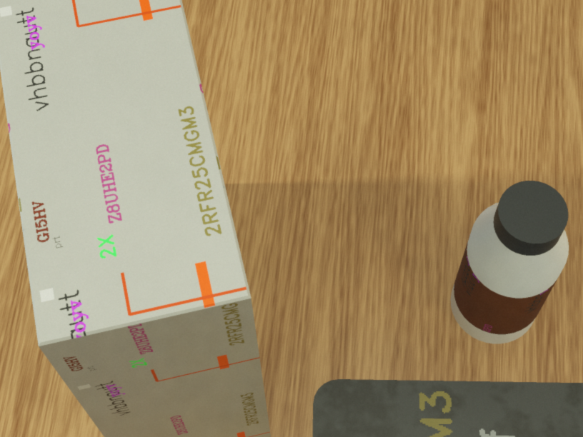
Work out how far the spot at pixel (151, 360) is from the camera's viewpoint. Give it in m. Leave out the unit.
0.367

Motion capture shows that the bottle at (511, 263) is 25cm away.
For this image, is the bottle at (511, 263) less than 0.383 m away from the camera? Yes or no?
Yes

